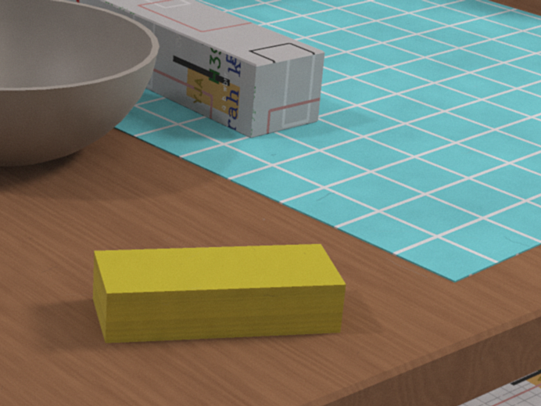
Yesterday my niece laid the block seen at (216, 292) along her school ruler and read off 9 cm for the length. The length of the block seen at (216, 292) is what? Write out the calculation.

True size = 9.0 cm, as given
There's nothing to calculate: the length is 9.0 cm.
